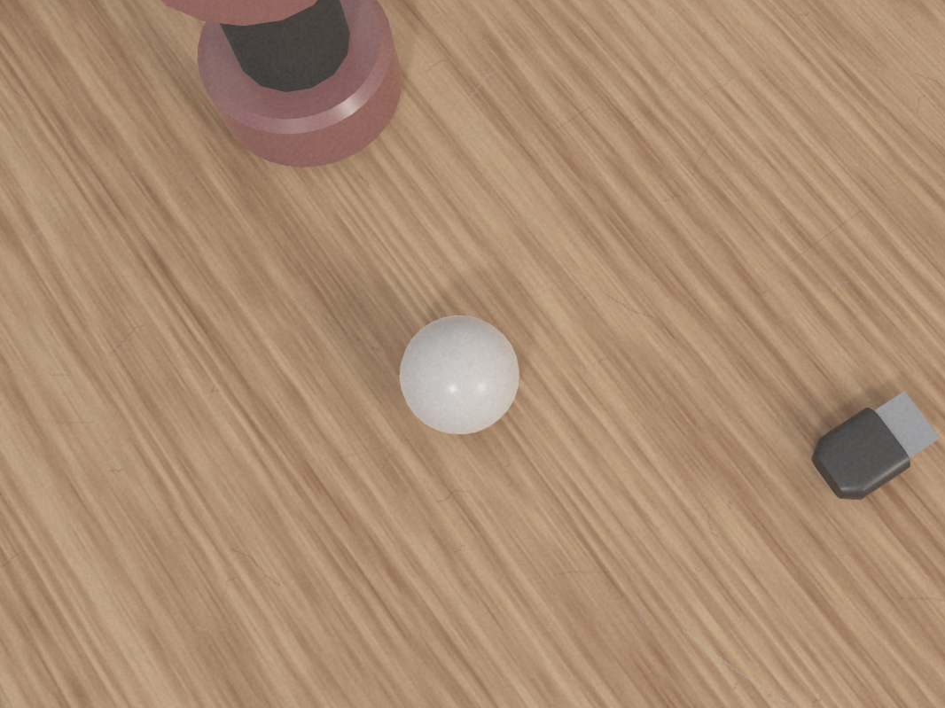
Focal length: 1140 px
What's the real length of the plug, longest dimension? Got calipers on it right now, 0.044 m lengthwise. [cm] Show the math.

Real size = 4.4 cm (given)
There's nothing to calculate: the length is 4.4 cm.
